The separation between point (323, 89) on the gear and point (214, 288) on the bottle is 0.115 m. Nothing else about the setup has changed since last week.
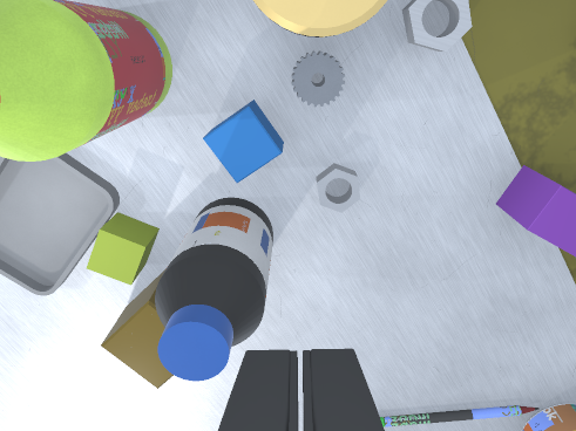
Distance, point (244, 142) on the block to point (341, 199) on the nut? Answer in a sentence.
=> It comes to 0.071 m.
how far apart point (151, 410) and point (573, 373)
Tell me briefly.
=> Straight line: 0.304 m.
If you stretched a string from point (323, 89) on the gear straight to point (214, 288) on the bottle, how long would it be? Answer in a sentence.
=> That's given as 0.115 m.
